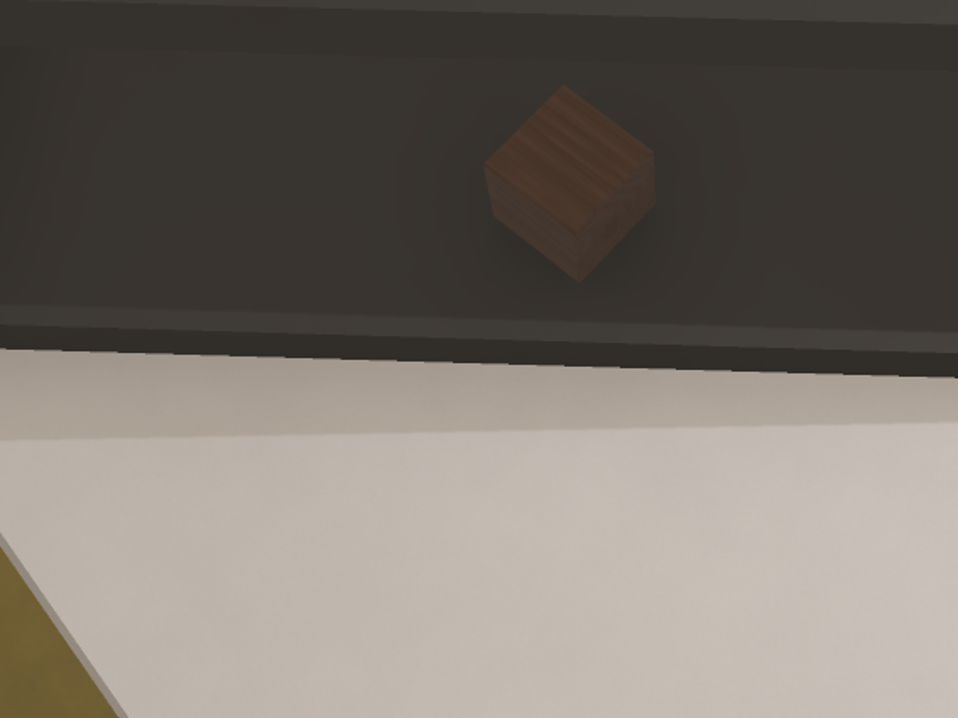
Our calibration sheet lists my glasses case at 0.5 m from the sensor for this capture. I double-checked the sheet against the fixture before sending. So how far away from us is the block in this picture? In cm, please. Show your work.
Physical size ≈ 3.7 cm
Edge pixels: (518, 130), (626, 233)
Size in pixels = √((626 − 518)² + (233 − 130)²) = 149 px
Focal length ≈ 1990 px
Depth = focal length × physical size / size in pixels = 1990 × 3.7 / 149 = 49.4 cm
